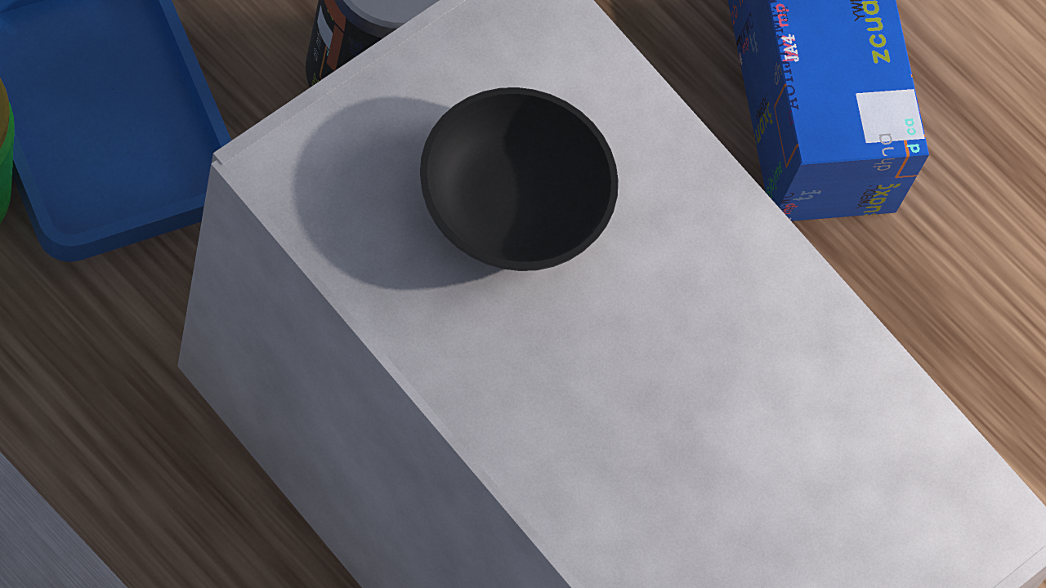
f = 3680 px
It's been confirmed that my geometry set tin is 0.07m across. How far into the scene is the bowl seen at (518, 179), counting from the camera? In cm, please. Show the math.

Physical size ≈ 8.2 cm
Endpoints: (421, 179), (618, 179)
Apparent size = 618 - 421 = 197 px
Depth = focal length × physical size / apparent size = 3680 × 8.2 / 197 = 153.2 cm
